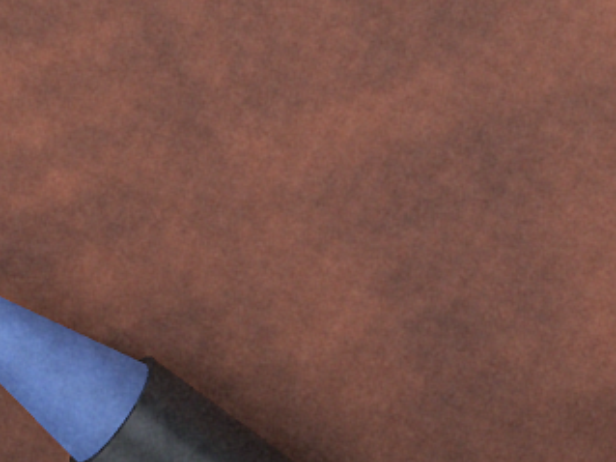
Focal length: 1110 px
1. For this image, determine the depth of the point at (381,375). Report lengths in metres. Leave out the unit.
0.096
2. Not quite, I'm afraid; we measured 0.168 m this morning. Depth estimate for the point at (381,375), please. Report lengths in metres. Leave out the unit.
0.168
